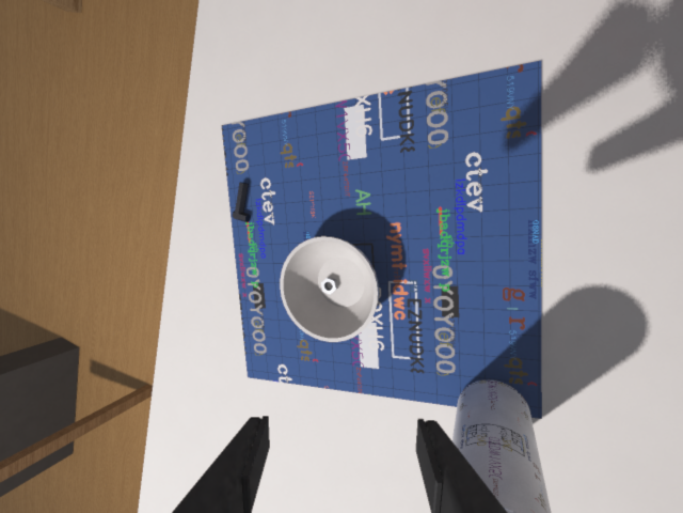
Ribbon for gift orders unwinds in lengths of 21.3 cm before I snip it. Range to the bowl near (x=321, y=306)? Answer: That's 31.8 cm.
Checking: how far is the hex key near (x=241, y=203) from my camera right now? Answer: The depth is 33.8 cm.
